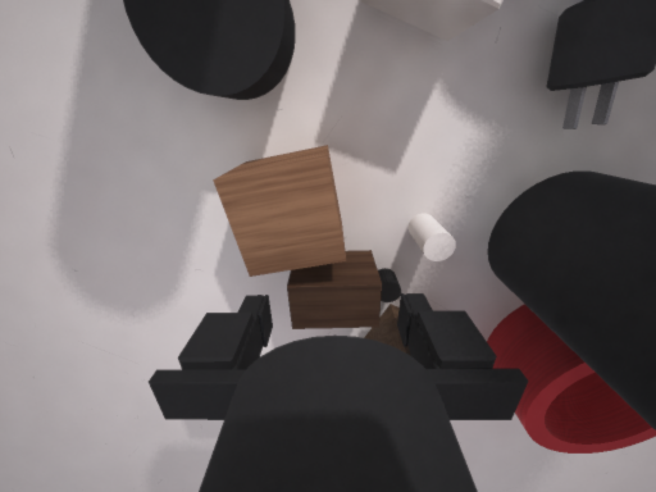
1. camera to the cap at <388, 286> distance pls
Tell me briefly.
Somewhere near 15.7 cm.
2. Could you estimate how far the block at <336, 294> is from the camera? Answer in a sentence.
It's 13.3 cm away.
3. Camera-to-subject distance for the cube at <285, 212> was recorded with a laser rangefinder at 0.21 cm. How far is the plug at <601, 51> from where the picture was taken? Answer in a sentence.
The camera is 9.9 cm from the plug at <601, 51>.
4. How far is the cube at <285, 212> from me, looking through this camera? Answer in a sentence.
I think there's been a mix-up: it looks like 10.7 cm, not 0.21 cm.
